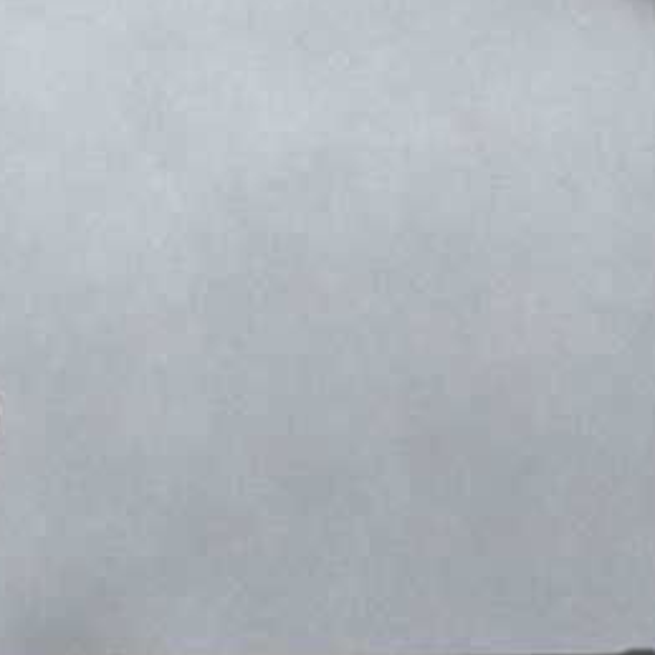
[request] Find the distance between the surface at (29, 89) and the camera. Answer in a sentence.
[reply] The z-distance from the camera to the surface at (29, 89) is 14 cm.
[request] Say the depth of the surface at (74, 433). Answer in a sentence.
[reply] Along the camera's viewing axis, the surface at (74, 433) is 13 cm out.
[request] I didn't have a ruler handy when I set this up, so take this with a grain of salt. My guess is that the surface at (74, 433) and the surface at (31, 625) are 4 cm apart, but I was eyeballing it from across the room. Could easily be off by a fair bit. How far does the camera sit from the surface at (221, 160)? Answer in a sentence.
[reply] Seen from the camera, the surface at (221, 160) lies at a depth of 14 cm.
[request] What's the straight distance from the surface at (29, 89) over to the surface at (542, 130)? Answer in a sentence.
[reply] Going straight from the surface at (29, 89) to the surface at (542, 130) covers 9 cm.
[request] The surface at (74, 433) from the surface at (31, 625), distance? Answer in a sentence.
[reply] The segment joining the surface at (74, 433) and the surface at (31, 625) has a length of 3 cm.
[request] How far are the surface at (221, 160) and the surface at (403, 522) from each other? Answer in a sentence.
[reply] Measured point to point, the surface at (221, 160) and the surface at (403, 522) are 7 cm apart.
